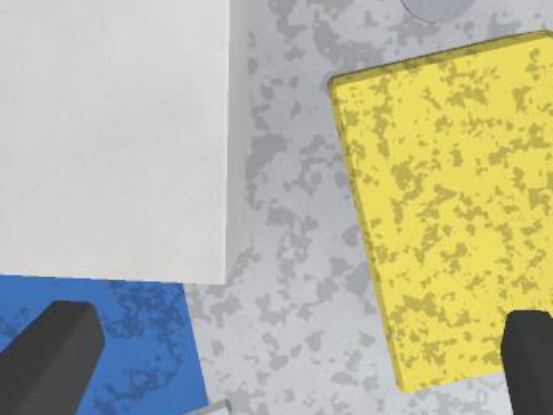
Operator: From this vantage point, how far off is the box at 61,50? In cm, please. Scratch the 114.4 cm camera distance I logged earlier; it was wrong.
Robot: Roughly 14.9 cm from the viewpoint.
